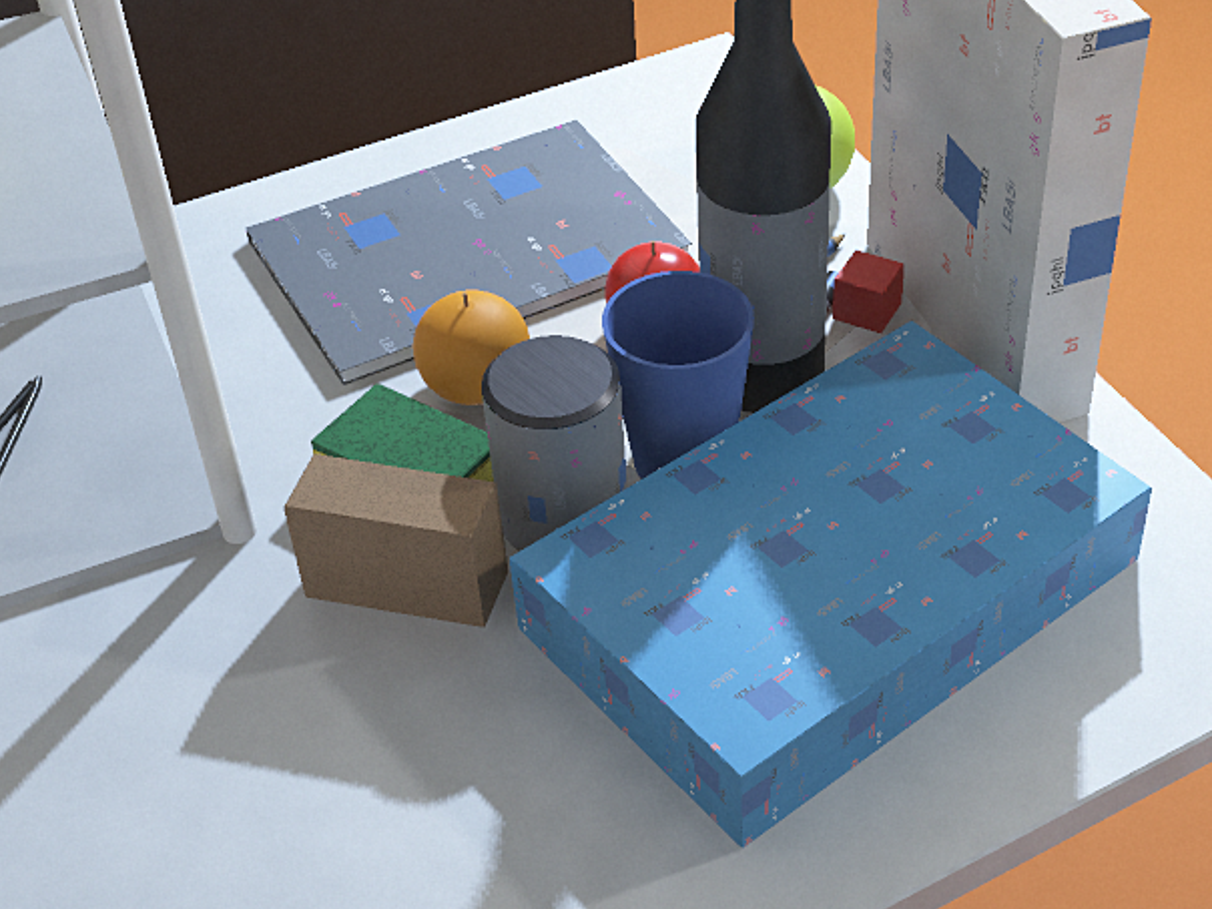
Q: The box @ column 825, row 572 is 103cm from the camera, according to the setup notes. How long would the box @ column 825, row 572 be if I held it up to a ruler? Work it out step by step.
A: Distance from the camera = 103.0 cm (your figure)
Endpoints: (608, 715), (1032, 405)
Size in pixels = sqrt((1032 - 608)**2 + (715 - 405)**2) = 525 px
Focal length ~ 1920 px
Physical size = distance from the camera * size in pixels / focal length = 103.0 * 525 / 1920 = 28.2 cm
